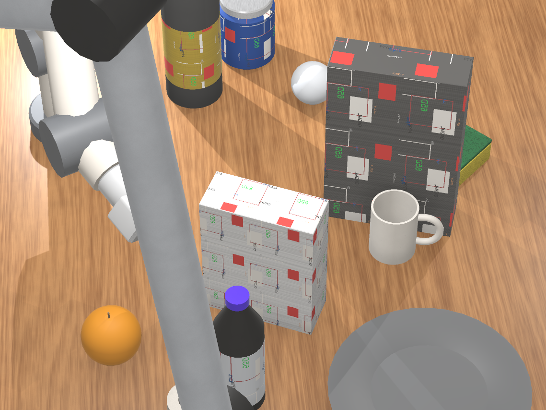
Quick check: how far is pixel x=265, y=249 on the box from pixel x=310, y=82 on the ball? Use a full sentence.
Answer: The straight-line distance between pixel x=265, y=249 on the box and pixel x=310, y=82 on the ball is 0.44 metres.
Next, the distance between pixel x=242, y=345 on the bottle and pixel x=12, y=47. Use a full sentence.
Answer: The 3D distance between pixel x=242, y=345 on the bottle and pixel x=12, y=47 comes to 0.83 metres.
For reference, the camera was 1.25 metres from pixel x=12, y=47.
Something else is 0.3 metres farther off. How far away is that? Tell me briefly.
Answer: It works out to 1.55 metres.
